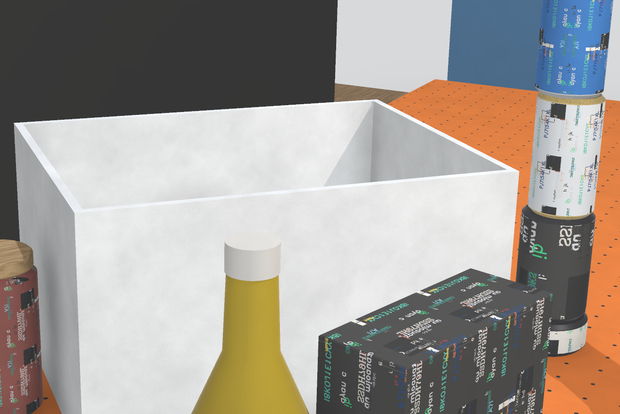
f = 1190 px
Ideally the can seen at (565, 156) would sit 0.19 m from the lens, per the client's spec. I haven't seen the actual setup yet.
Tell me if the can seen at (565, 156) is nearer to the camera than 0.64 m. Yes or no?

no

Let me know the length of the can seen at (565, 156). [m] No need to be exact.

0.12 m

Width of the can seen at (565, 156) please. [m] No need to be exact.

0.06 m

